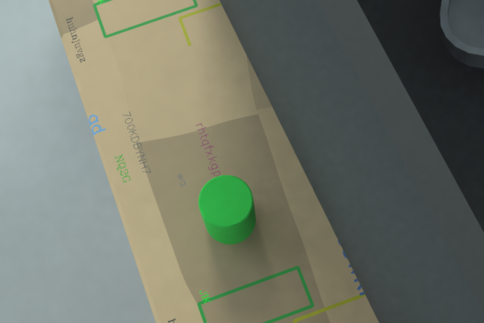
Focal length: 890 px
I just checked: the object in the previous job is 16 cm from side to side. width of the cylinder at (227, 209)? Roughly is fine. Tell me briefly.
Close to 2 cm.

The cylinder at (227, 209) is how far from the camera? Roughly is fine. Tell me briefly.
Approximately 39 cm.

